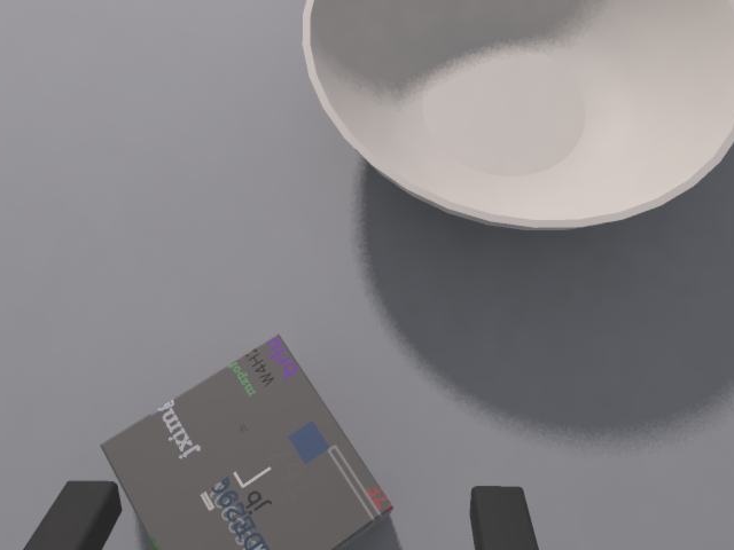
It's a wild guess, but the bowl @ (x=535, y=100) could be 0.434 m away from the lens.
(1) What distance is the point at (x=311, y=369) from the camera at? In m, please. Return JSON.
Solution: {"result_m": 0.269}
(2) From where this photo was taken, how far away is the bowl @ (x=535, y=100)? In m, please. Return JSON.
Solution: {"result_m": 0.317}
